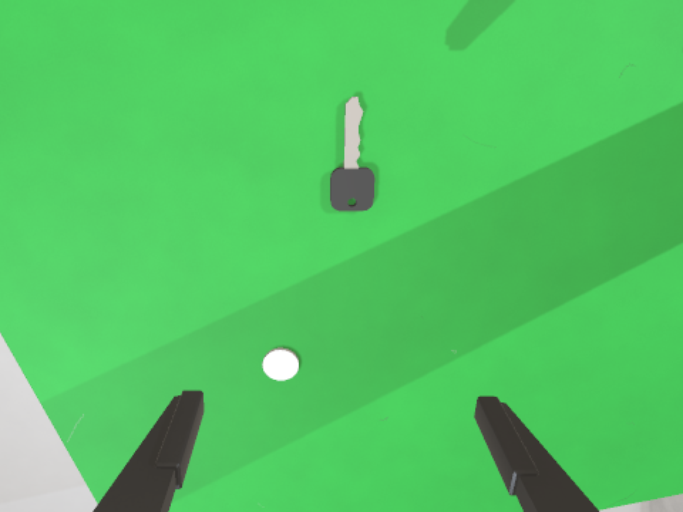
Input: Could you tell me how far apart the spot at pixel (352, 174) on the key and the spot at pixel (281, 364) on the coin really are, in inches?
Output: Approximately 4.1 inches
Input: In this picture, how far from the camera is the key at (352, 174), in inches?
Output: Approximately 8.8 inches
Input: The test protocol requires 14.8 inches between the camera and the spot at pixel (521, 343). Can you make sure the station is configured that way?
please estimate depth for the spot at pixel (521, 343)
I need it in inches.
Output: Approximately 10.5 inches
